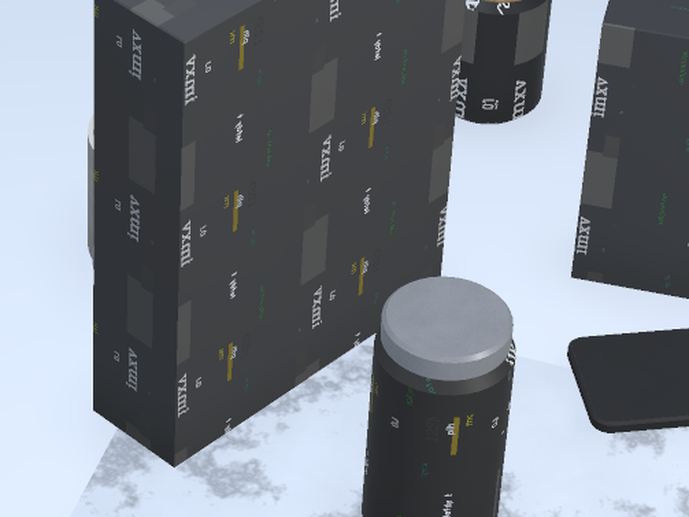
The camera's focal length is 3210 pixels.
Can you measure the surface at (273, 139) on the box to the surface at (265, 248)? Around 0.07 meters, point to point.
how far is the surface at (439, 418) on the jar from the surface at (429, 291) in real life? The distance is about 0.06 meters.
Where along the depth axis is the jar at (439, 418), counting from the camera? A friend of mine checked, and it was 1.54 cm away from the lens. That 1.54 cm doesn't fit this picture. I'd estimate 1.54 meters.
